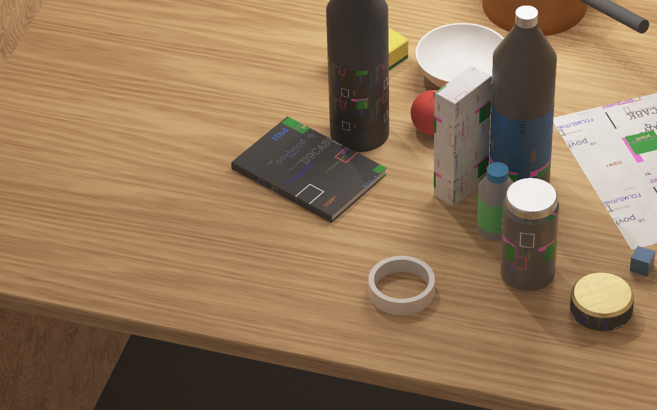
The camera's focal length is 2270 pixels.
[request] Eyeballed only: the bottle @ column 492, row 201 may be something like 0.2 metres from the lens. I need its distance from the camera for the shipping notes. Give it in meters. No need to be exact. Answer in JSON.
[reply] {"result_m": 3.1}
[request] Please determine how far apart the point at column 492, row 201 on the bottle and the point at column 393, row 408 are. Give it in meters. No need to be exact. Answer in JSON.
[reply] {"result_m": 1.1}
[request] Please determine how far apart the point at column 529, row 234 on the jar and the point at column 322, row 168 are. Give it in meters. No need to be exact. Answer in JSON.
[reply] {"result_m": 0.4}
